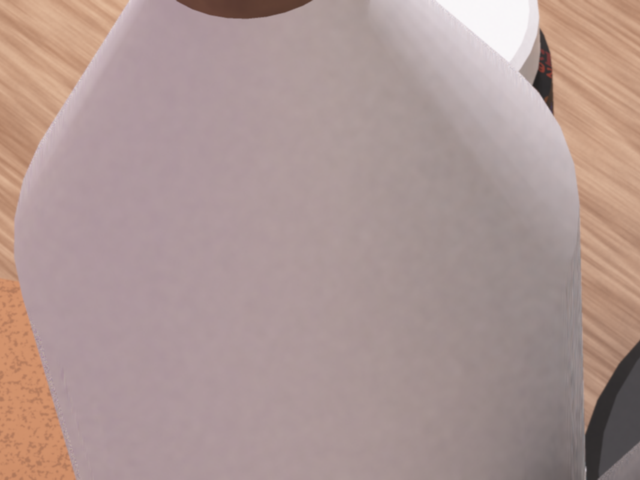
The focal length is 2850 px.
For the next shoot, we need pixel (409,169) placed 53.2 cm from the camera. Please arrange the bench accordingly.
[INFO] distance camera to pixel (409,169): 40.4 cm.
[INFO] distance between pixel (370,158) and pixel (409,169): 0.7 cm.
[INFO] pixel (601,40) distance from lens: 76 cm.
